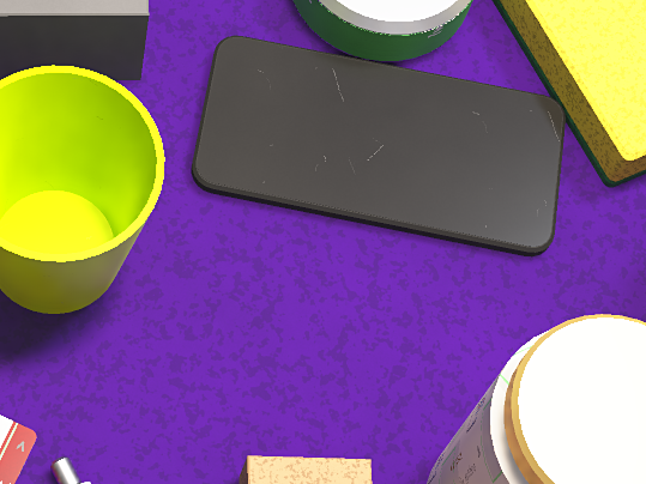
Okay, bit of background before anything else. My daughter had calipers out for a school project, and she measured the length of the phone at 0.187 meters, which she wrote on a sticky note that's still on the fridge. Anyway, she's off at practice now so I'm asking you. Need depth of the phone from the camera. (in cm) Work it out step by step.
Real span ≈ 18.7 cm (from the question)
Edge pixels: (202, 109), (558, 180)
Span in pixels = √((558 - 202)² + (180 - 109)²) = 363 px
Focal length ≈ 1900 px
Depth = focal length × real span / span in pixels = 1900 × 18.7 / 363 = 97.9 cm
